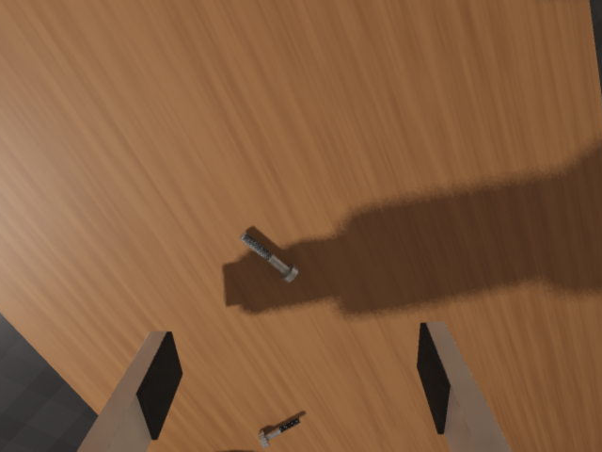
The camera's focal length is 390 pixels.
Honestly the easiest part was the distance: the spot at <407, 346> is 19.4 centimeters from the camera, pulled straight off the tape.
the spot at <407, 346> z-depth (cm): 19.4
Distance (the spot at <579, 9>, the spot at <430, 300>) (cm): 14
